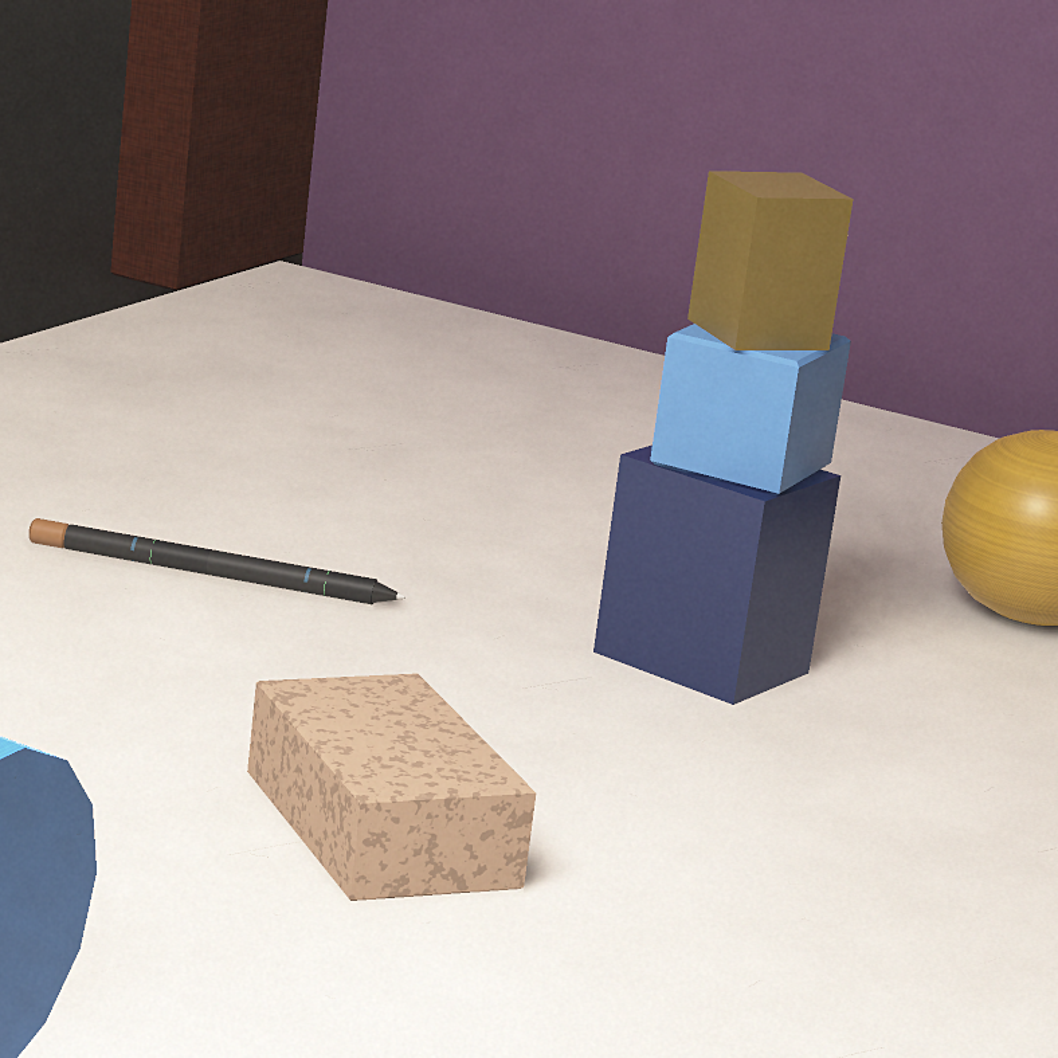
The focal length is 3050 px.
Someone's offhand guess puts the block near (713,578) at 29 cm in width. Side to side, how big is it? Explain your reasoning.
Depth: about 94.3 cm
Edges: (606, 561), (821, 593)
Size in pixels = sqrt((821 - 606)^2 + (593 - 561)^2) = 217 px
Physical size = depth * size in pixels / focal length = 94.3 * 217 / 3050 = 6.7 cm
